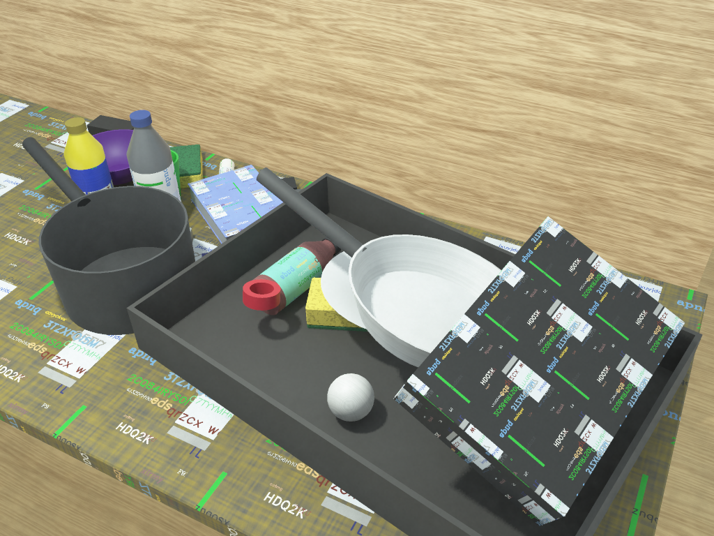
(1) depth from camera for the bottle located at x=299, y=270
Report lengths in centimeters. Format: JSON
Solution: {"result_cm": 101.7}
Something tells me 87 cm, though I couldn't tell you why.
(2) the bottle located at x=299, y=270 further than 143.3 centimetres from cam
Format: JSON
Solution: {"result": false}
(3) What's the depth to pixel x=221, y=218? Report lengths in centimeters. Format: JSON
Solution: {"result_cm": 115.1}
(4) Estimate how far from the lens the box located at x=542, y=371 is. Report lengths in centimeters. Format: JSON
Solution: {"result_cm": 74}
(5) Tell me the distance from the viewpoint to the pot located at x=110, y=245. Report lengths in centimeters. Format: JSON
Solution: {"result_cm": 112.4}
